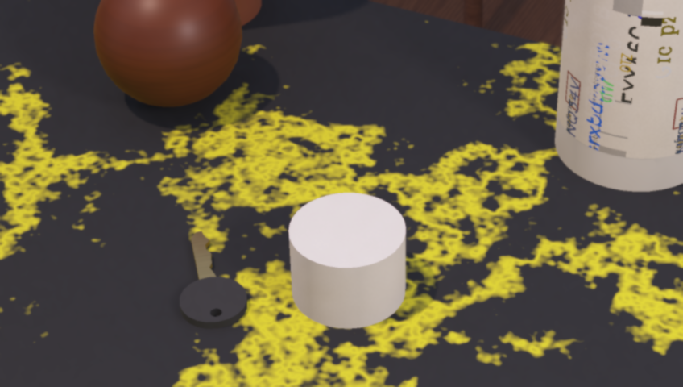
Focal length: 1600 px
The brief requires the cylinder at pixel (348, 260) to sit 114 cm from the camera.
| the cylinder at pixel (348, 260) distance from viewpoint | 51.2 cm |
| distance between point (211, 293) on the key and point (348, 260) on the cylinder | 5.3 cm |
